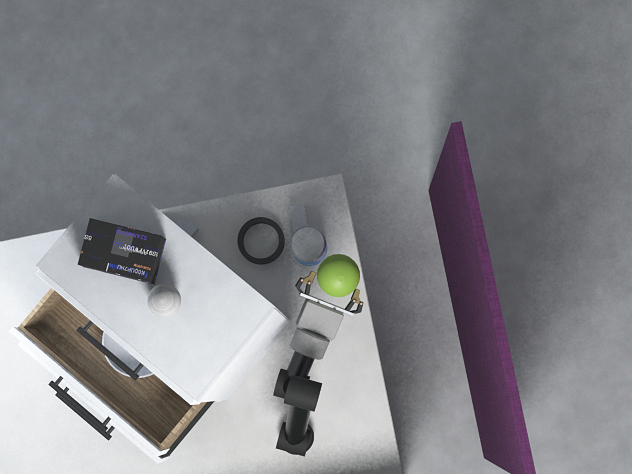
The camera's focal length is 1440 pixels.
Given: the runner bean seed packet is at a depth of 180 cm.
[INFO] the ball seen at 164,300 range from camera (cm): 241
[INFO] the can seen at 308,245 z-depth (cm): 292
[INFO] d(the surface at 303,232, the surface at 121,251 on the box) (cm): 59
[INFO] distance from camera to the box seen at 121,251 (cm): 241
